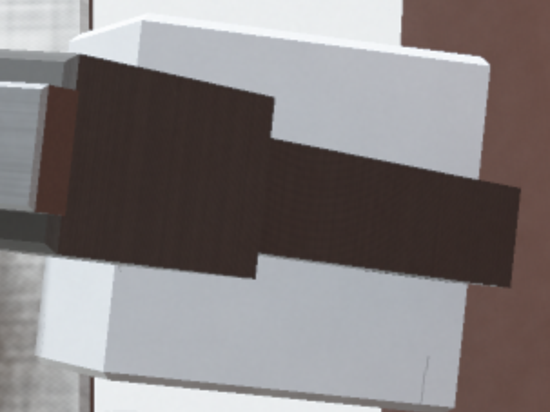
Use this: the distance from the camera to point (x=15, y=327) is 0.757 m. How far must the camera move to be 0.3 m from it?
0.457 m
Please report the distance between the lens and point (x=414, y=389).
0.51 m
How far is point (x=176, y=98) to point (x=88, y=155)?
0.021 m
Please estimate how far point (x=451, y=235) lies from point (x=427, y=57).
0.044 m
